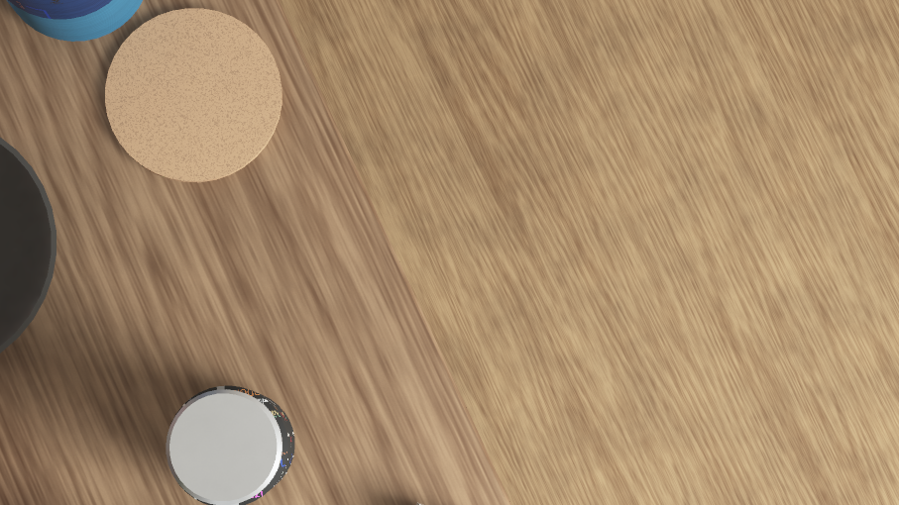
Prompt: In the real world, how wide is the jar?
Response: Roughly 0.063 metres.

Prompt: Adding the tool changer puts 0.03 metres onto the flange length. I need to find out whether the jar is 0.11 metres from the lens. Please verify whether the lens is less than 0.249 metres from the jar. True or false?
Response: False.

